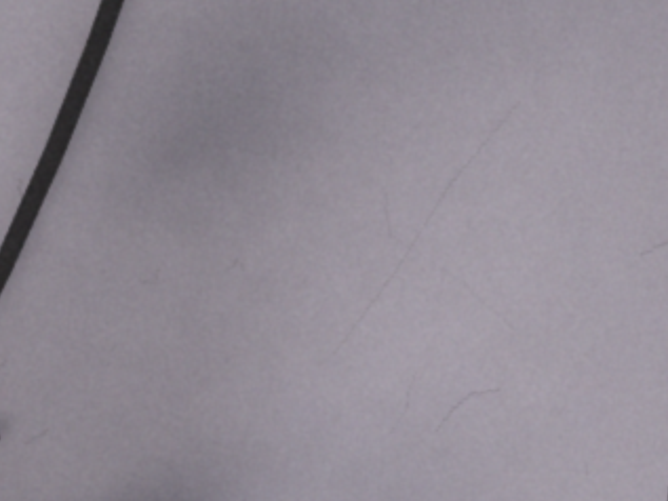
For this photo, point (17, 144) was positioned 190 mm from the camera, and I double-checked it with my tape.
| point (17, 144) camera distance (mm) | 190 |
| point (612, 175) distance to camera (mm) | 228 |
